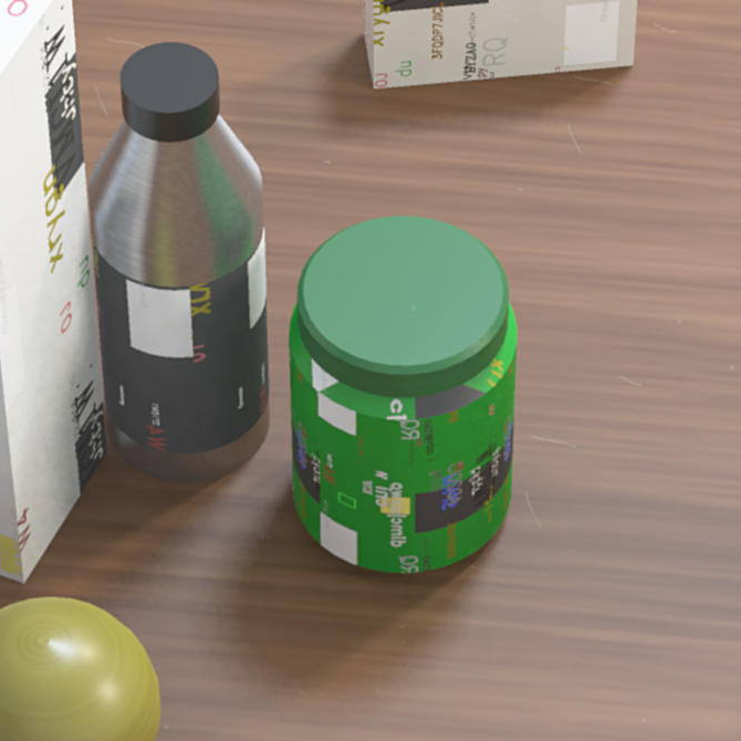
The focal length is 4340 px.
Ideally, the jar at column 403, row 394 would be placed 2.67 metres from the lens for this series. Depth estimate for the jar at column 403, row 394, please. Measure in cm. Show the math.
Actual size ~ 7.0 cm
Opposite edges: (290, 394), (514, 394)
Size in the image = 514 - 290 = 224 px
Distance from the camera = focal length * actual size / size in the image = 4340 * 7.0 / 224 = 135.6 cm
